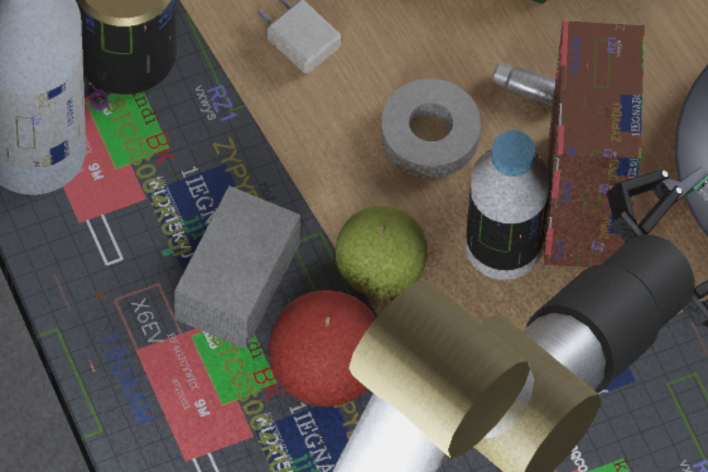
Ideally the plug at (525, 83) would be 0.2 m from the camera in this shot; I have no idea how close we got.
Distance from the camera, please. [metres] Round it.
4.1 m.

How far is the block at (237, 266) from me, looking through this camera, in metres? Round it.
4 m.

